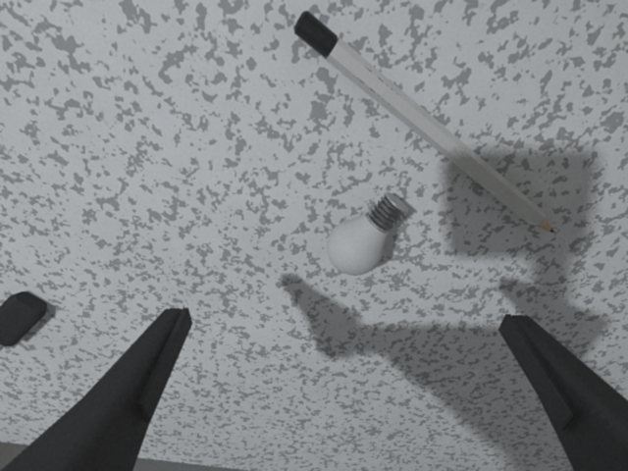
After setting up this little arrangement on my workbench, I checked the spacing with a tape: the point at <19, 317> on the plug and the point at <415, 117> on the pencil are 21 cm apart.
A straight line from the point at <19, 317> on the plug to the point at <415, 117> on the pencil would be 21 cm long.
